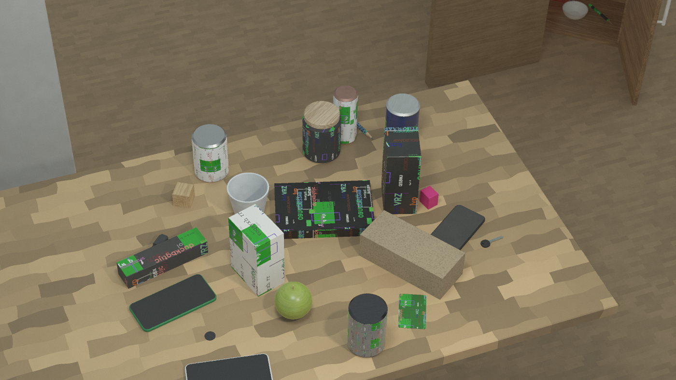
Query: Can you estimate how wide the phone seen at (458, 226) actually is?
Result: Looks like 7 cm.
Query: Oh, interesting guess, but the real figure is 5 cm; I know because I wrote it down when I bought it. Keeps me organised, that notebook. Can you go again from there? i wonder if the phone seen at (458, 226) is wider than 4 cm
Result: Yes
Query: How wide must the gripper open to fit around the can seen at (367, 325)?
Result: 5 cm
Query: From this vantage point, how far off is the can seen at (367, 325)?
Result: Depth: 172 cm.
